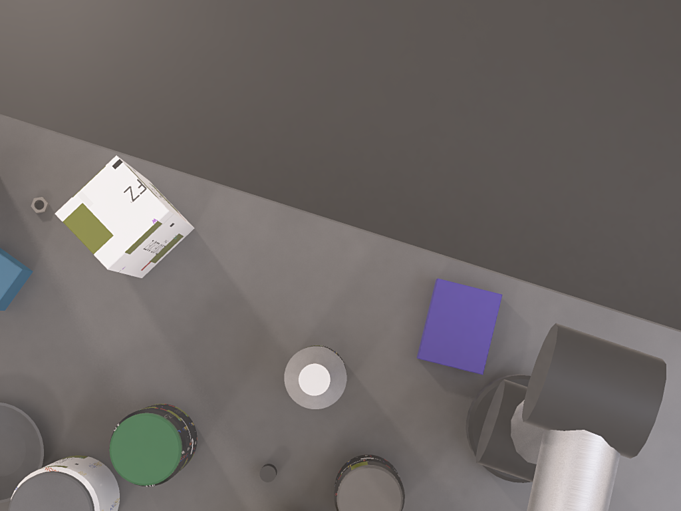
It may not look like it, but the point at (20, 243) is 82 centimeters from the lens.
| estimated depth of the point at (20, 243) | 82 centimeters. |
